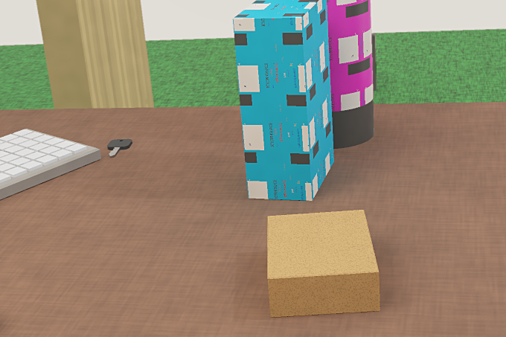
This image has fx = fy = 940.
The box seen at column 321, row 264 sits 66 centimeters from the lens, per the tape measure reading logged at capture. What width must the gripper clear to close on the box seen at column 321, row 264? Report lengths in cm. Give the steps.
Depth ≈ 66.0 cm (from the question)
Opposite edges: (267, 266), (376, 260)
Size in pixels = √((376 - 267)² + (266 - 260)²) = 109 px
True size = depth × size in pixels / focal length = 66.0 × 109 / 940 = 7.7 cm
